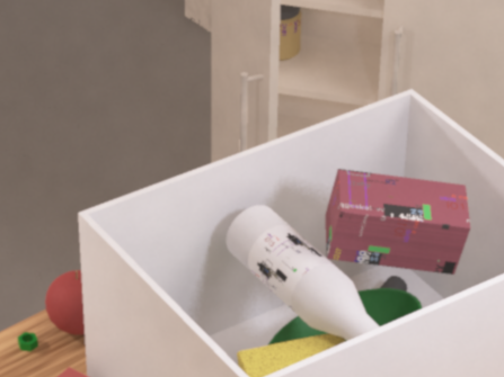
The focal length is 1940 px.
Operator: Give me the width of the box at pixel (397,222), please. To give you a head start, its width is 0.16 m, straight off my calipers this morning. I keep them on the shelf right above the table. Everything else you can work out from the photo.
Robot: 0.16 m
